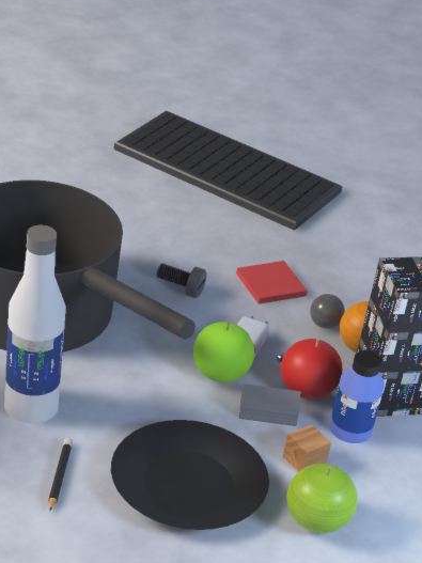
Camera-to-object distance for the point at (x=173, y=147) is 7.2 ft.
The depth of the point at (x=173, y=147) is 7.2 ft.
